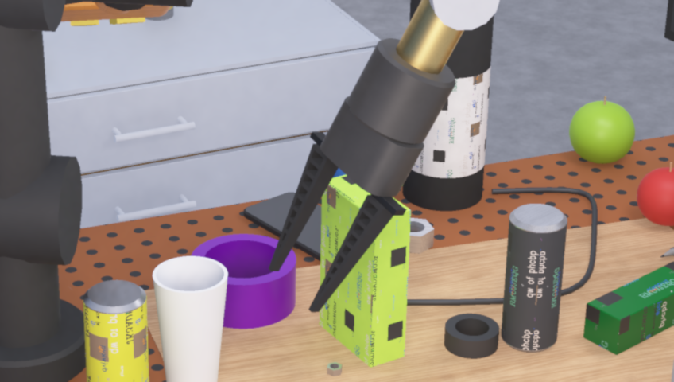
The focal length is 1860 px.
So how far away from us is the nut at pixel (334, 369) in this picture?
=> 5.6ft
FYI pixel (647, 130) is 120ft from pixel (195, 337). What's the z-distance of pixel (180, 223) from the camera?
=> 6.4ft
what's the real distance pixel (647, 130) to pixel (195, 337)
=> About 8.6ft, going by the photo. Is 120ft a typo?
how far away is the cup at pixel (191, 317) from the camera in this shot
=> 5.3ft
